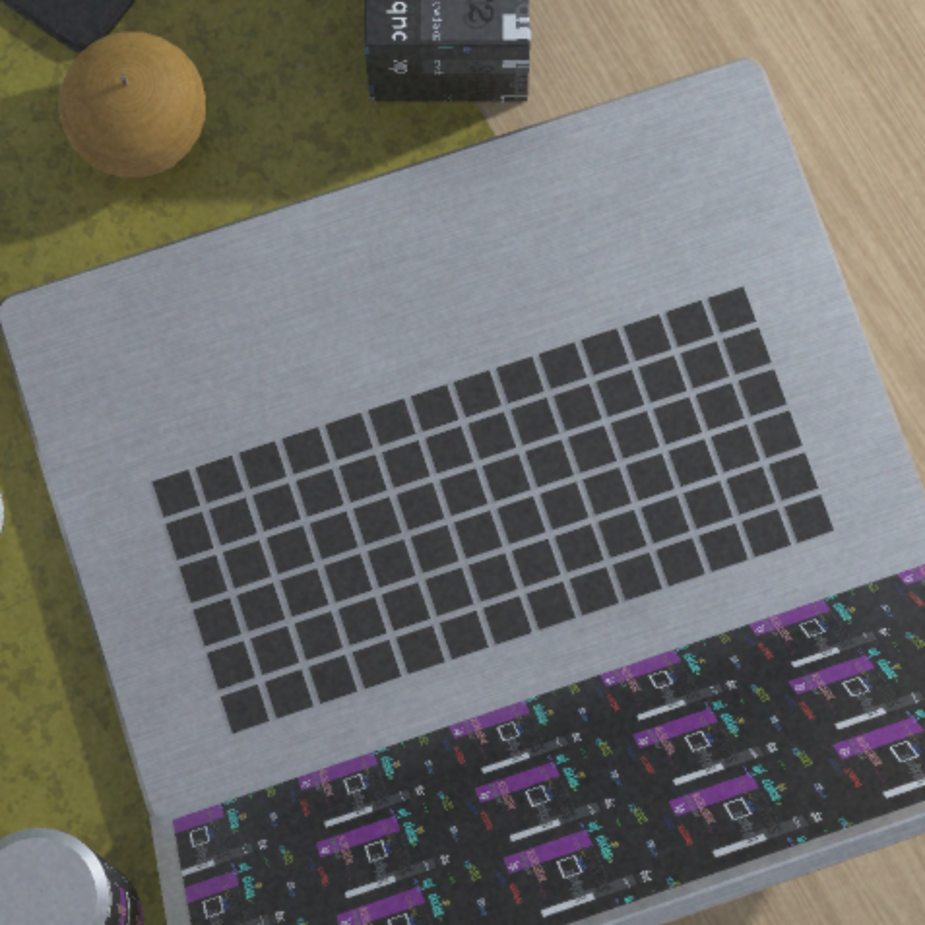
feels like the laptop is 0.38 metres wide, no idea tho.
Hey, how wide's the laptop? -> 0.35 metres
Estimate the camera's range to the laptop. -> 1.36 metres
